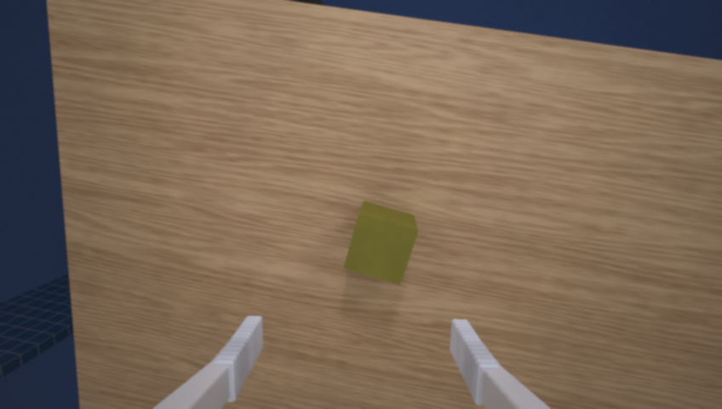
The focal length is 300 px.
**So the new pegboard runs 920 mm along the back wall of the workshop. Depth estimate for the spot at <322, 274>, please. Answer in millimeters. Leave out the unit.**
291

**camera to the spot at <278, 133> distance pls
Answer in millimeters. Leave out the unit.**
265

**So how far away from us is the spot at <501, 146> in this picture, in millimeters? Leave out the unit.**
250

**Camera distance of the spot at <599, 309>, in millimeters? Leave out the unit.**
273

